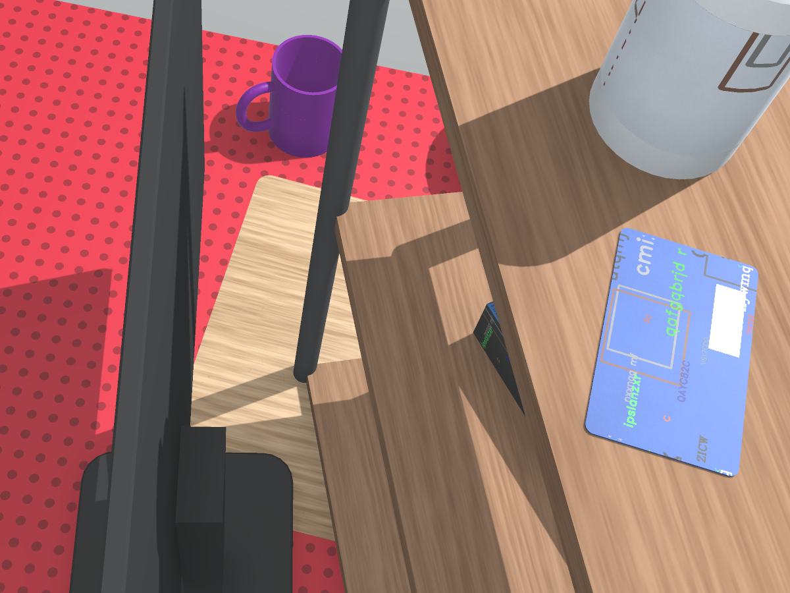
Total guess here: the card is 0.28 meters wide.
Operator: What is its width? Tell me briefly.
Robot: The card: about 0.054 meters.
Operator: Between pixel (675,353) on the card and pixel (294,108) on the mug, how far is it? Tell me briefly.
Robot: Approximately 0.655 meters.
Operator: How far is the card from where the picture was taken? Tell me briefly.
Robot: About 0.368 meters from the camera.
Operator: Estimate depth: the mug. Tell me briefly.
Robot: 0.964 meters from the camera.
